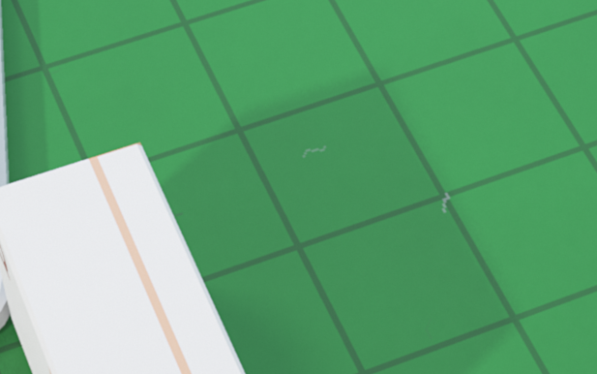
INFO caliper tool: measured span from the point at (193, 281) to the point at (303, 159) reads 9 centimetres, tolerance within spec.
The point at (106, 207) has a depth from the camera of 41.2 centimetres.
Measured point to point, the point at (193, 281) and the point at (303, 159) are 9 centimetres apart.
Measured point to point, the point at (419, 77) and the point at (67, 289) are 13.7 centimetres apart.
